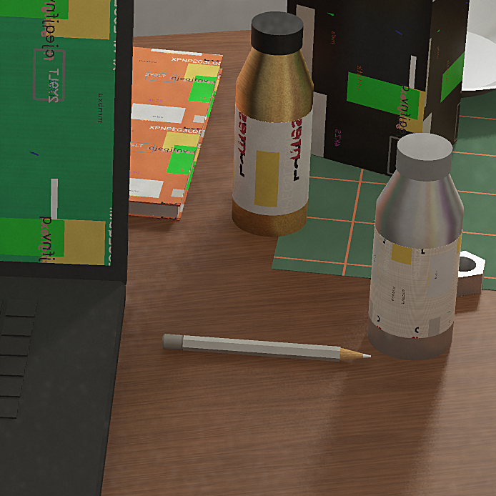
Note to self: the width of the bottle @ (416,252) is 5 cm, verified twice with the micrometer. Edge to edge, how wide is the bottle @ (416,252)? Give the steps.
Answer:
True size = 5.0 cm, as given
No estimate is needed, so the answer is 5.0 cm.
